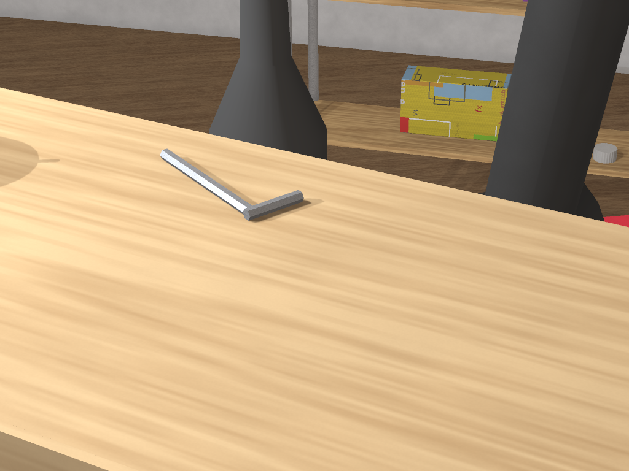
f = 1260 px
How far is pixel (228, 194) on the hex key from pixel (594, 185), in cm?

254

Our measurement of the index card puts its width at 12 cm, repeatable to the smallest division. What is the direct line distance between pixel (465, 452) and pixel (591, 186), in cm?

265

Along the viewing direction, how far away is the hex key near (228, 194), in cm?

51

